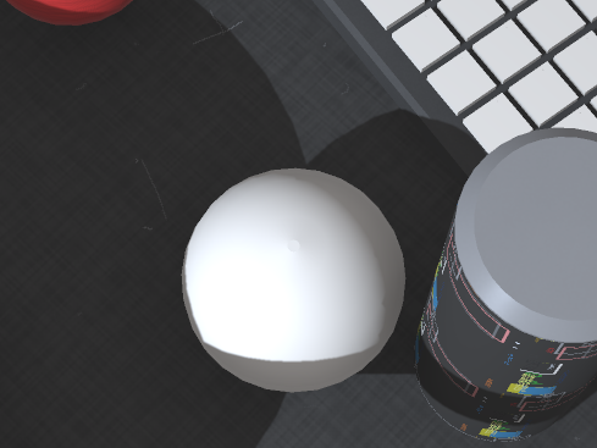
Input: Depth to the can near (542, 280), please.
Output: 340 millimeters.
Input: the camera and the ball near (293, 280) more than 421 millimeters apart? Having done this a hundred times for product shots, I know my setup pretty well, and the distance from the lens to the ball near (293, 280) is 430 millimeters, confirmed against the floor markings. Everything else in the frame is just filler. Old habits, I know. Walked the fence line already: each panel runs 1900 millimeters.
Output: Yes.
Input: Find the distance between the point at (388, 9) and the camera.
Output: 514 millimeters.
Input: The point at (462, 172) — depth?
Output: 503 millimeters.
